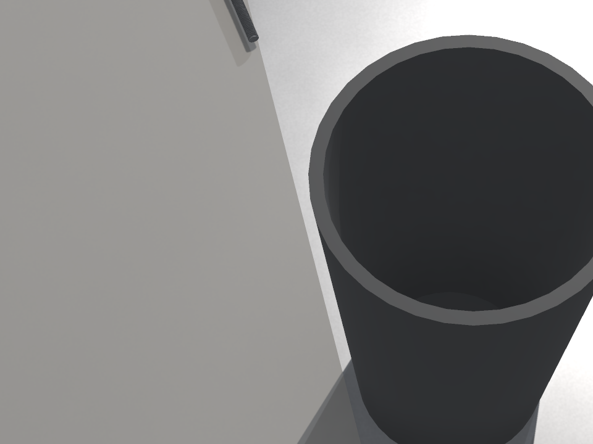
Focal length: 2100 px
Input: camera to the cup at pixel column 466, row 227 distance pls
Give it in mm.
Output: roughly 498 mm
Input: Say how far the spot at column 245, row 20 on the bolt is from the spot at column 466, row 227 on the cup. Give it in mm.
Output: roughly 99 mm
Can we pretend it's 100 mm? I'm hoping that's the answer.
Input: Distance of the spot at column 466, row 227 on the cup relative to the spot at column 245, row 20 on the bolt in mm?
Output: roughly 99 mm
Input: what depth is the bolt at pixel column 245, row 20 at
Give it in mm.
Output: roughly 561 mm
